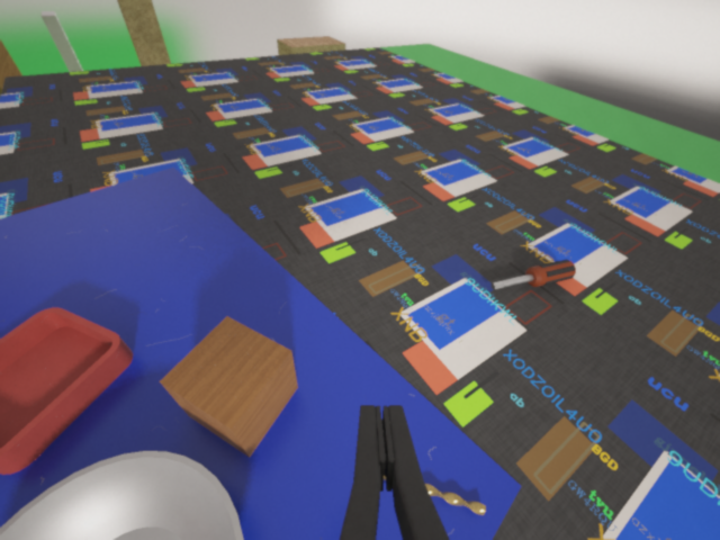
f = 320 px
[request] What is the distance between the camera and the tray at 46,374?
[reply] Seen from the camera, the tray at 46,374 lies at a depth of 9 inches.
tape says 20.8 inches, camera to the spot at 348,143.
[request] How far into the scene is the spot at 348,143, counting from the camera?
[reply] Seen from the camera, the spot at 348,143 lies at a depth of 20.8 inches.
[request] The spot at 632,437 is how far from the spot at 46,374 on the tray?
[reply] A straight line from the spot at 46,374 on the tray to the spot at 632,437 would be 16.5 inches long.
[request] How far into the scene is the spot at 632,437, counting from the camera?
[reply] The z-distance from the camera to the spot at 632,437 is 9 inches.
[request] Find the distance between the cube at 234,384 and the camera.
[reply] In camera coordinates, the cube at 234,384 has a depth of 7.2 inches.
